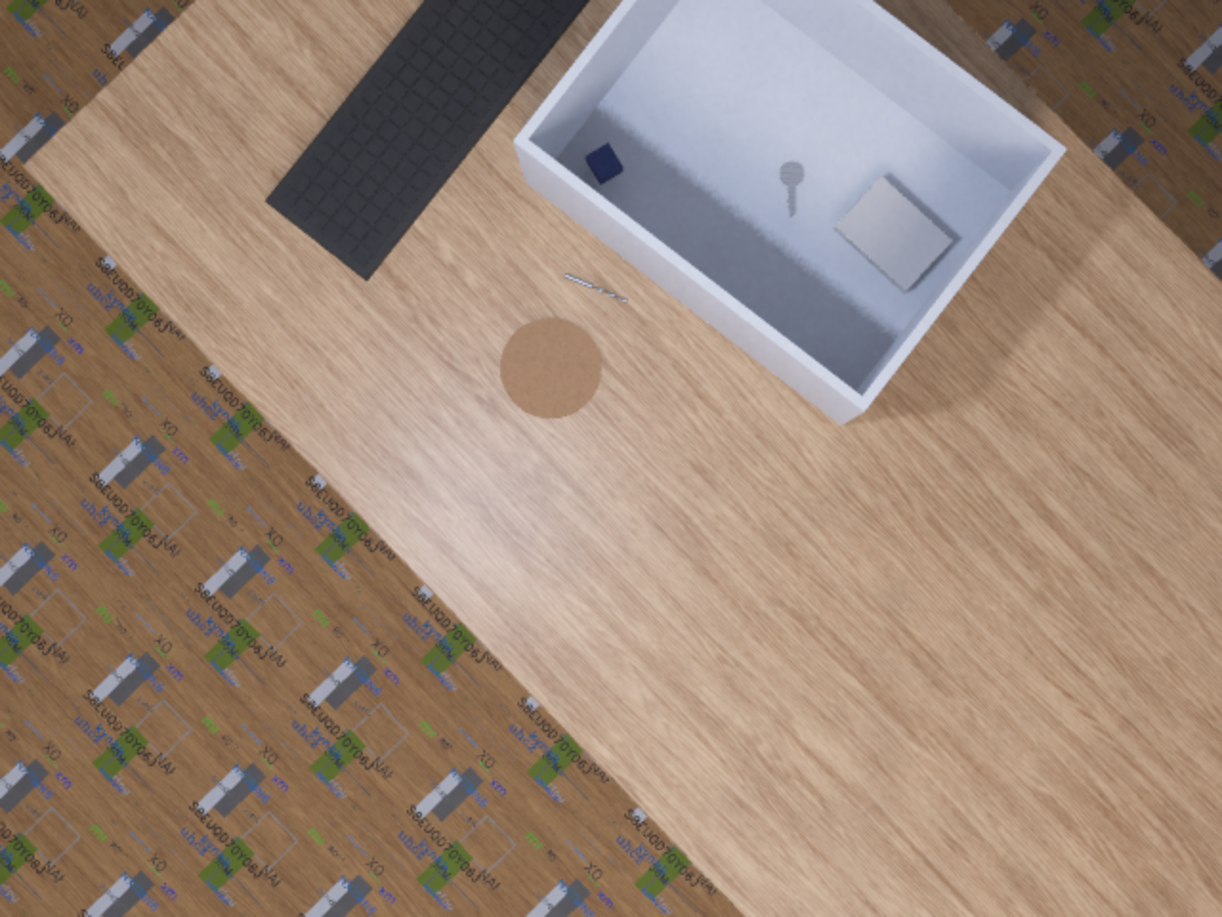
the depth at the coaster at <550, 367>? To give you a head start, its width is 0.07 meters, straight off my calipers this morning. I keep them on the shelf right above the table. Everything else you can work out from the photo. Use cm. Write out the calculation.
Actual size ~ 7.0 cm, as given
Edge pixels: (515, 403), (585, 332)
Size in the image = sqrt((585 - 515)**2 + (403 - 332)**2) = 100 px
Focal length ~ 2140 px
Depth = focal length * actual size / size in the image = 2140 * 7.0 / 100 = 149.8 cm
